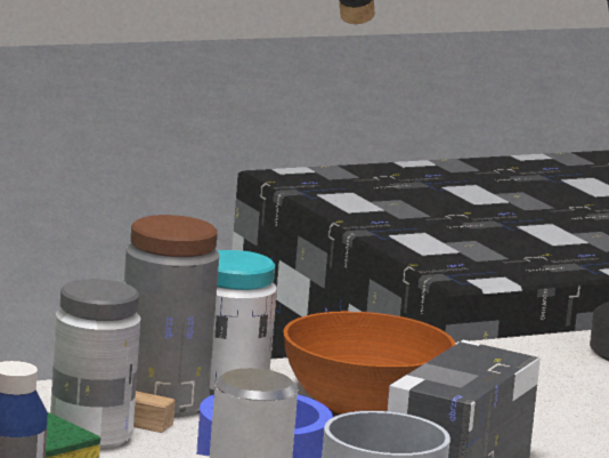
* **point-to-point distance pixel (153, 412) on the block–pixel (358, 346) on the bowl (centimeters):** 21
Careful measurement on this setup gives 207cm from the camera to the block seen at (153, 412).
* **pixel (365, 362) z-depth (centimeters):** 221
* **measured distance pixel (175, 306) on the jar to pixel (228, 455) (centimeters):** 31
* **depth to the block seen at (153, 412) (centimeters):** 207
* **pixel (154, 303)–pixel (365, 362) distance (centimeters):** 21
